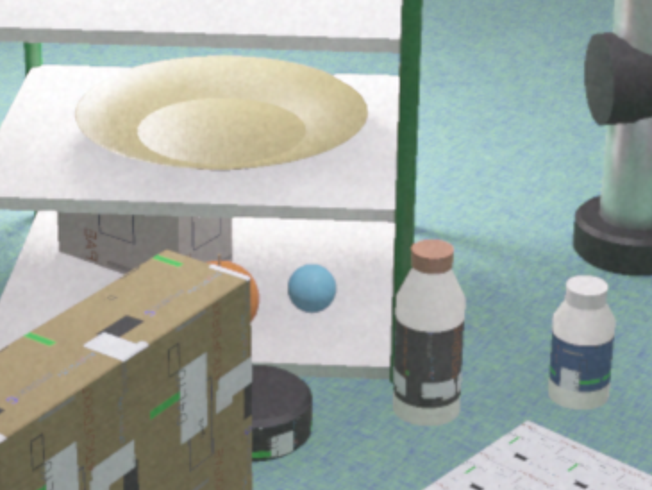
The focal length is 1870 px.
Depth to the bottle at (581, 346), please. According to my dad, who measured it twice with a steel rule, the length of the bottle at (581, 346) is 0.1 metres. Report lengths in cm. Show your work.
True span: about 10.0 cm, as given
Opposite edges: (577, 409), (587, 277)
Span in the image = sqrt((587 - 577)^2 + (409 - 277)^2) = 132 px
Depth = focal length * true span / span in the image = 1870 * 10.0 / 132 = 141.7 cm
